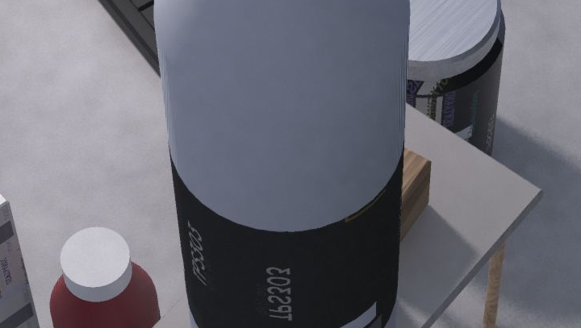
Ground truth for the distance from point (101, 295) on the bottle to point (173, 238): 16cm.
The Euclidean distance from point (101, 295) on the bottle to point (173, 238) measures 16cm.
